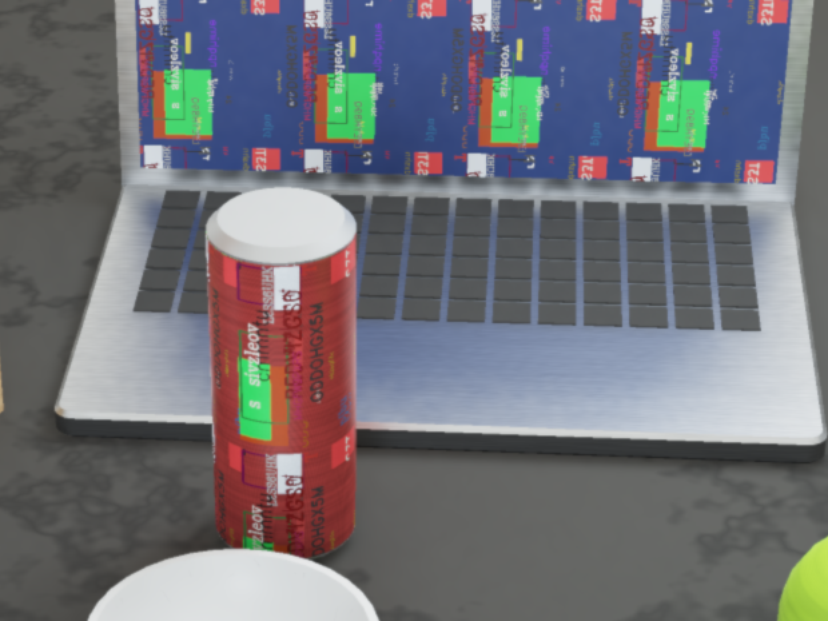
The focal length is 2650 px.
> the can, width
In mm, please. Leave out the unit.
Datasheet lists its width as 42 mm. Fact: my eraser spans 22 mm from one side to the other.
42
